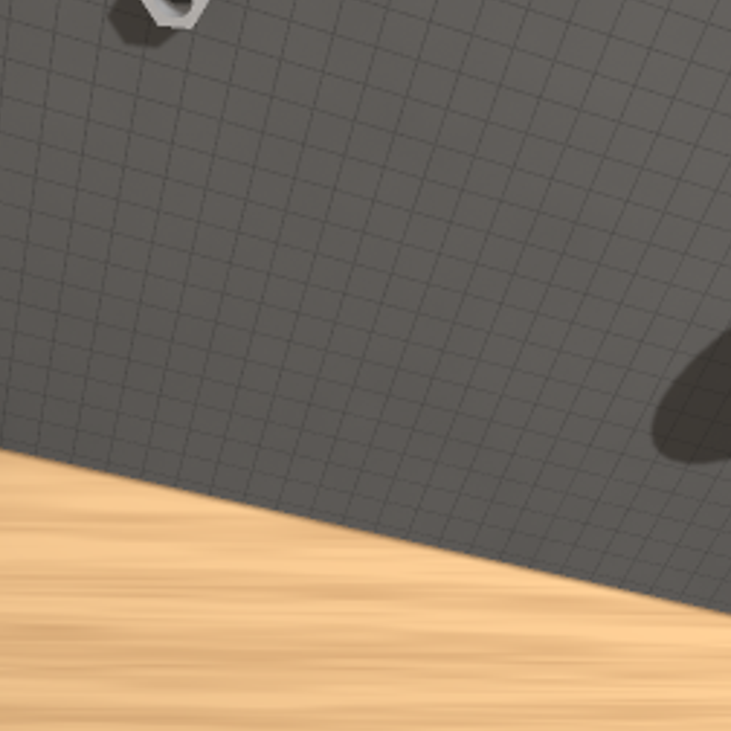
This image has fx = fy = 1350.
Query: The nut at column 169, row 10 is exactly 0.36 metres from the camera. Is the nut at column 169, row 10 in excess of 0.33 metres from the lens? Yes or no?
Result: Yes.
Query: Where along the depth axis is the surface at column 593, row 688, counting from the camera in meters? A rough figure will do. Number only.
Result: 0.53
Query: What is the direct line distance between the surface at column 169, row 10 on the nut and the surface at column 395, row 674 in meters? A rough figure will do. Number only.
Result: 0.28
